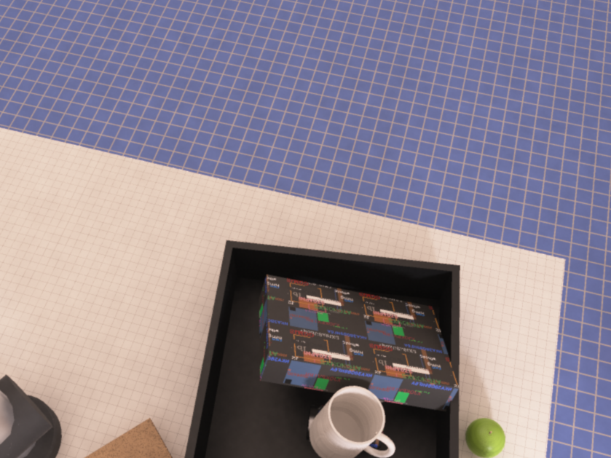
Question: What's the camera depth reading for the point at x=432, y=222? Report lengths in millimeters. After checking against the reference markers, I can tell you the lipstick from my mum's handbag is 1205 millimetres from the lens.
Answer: 2095

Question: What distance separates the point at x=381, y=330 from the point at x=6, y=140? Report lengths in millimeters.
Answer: 883

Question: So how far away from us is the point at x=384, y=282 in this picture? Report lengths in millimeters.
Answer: 1261

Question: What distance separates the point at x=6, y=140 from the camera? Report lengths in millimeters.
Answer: 1463

